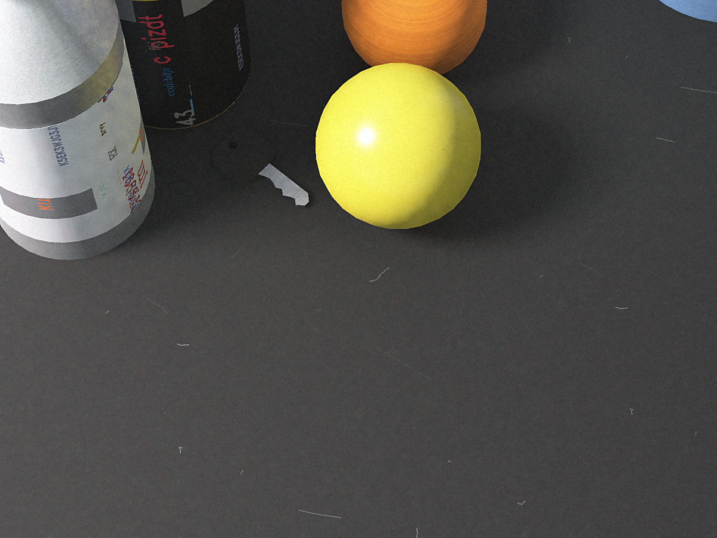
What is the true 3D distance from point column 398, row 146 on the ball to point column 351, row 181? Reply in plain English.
~25 millimeters
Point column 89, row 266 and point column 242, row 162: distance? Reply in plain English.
Somewhere around 77 millimeters.
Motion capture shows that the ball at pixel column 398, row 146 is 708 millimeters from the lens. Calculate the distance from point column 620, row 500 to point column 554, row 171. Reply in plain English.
I get 148 millimeters.
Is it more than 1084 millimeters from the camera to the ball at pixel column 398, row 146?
No
